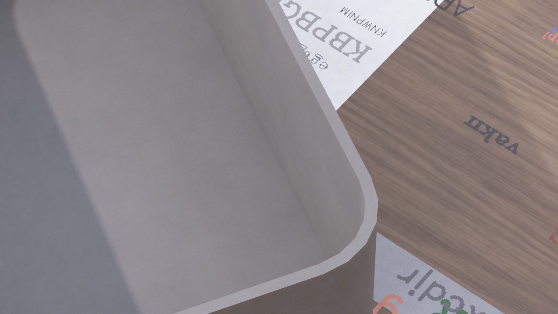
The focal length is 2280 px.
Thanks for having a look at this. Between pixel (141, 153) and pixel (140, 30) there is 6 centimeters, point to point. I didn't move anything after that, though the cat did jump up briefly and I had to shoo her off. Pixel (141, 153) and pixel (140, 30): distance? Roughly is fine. 6 centimeters.
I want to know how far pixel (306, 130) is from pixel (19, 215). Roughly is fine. 12 centimeters.
